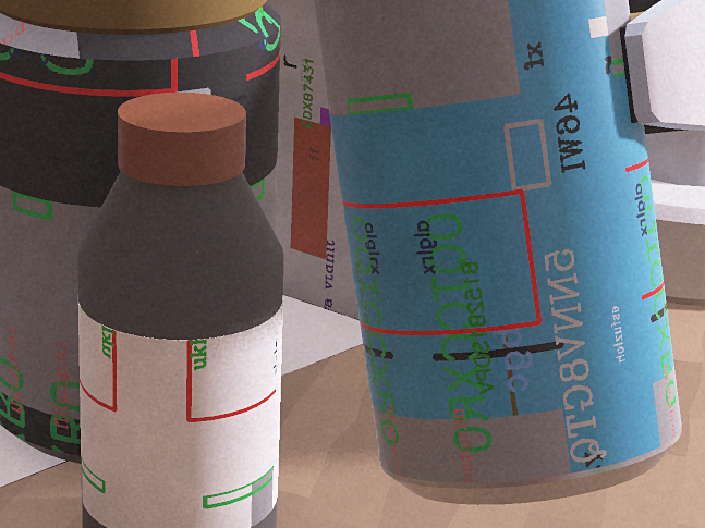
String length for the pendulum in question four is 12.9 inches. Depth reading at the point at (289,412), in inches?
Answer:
21.1
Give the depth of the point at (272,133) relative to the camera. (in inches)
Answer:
19.3
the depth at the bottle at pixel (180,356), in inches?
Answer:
16.5
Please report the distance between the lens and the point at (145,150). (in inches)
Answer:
16.2
